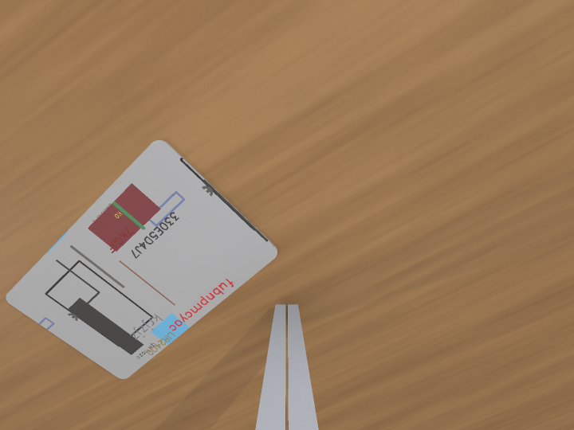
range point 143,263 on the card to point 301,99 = 0.076m
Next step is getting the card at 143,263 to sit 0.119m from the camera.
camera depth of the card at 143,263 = 0.126m
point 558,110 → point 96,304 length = 0.164m
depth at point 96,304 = 0.133m
